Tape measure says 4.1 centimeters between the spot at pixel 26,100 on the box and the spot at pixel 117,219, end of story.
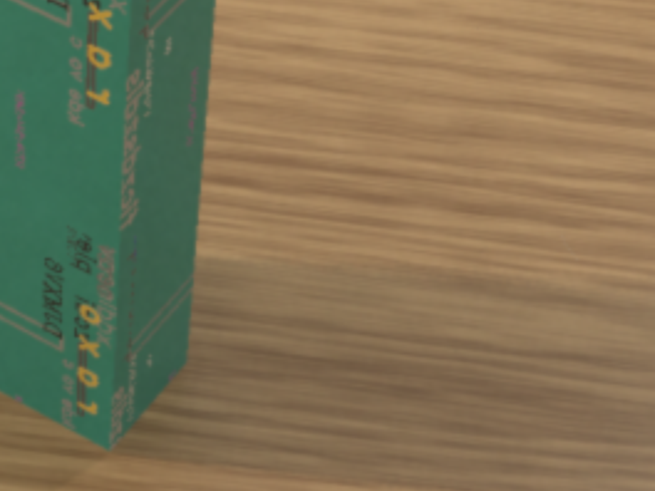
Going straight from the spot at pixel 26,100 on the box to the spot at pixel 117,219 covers 4.1 centimeters.
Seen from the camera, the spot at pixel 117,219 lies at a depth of 63.5 centimeters.
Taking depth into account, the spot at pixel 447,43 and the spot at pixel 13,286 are 23.2 centimeters apart.
